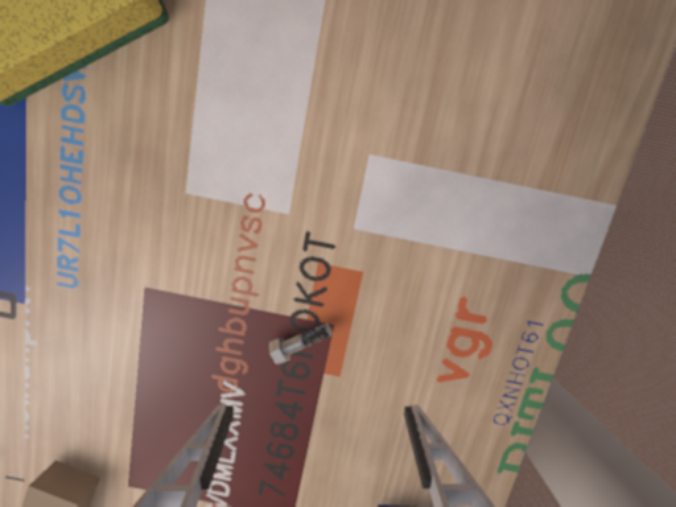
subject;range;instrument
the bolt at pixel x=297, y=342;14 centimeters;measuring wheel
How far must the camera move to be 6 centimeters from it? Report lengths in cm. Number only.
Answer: 8
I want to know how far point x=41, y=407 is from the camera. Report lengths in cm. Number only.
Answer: 15.8
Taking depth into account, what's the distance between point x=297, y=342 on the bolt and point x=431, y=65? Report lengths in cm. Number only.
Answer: 11.9
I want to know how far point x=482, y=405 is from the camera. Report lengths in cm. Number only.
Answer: 15.2
